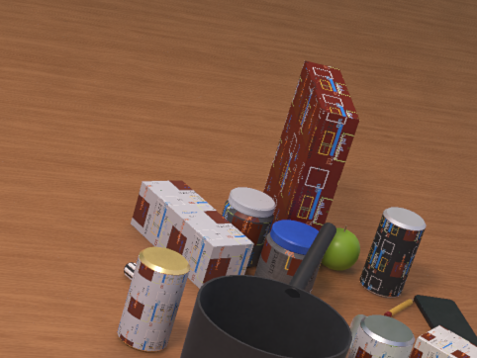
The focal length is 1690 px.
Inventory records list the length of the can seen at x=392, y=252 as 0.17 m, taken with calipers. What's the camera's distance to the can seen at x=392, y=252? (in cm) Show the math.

Physical size: about 17.0 cm (as stated)
Endpoints: (376, 295), (407, 210)
Apparent size = sqrt((407 - 376)^2 + (295 - 210)^2) = 90 px
Depth = focal length * physical size / apparent size = 1690 * 17.0 / 90 = 319.2 cm
